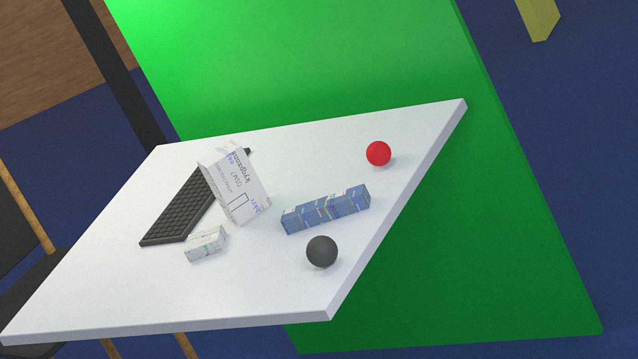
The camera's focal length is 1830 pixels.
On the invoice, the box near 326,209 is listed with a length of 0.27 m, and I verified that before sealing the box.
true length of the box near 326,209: 0.27 m.
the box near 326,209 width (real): 0.07 m.
